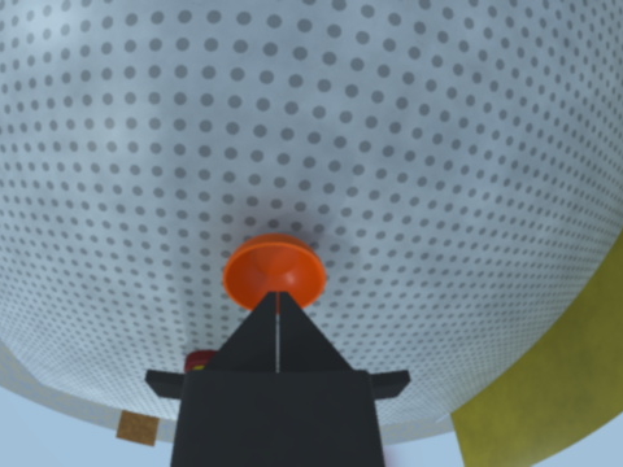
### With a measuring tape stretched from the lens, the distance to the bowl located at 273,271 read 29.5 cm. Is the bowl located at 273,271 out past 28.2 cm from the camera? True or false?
True

